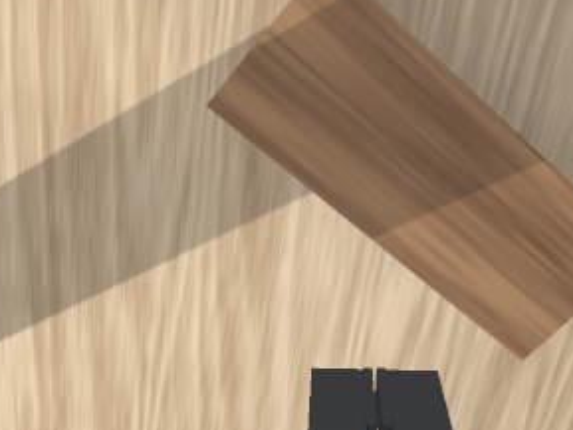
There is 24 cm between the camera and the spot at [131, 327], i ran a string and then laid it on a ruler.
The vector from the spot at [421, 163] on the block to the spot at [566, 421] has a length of 16.4 cm.
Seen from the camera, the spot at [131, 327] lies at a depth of 24 cm.
